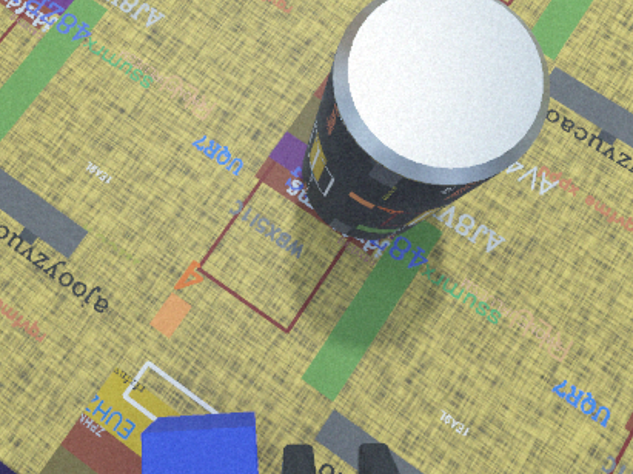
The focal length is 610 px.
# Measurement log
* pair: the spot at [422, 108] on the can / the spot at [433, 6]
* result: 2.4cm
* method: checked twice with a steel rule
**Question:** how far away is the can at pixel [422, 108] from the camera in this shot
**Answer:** Approx. 13.1cm

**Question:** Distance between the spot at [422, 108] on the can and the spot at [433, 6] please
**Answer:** 2.4cm

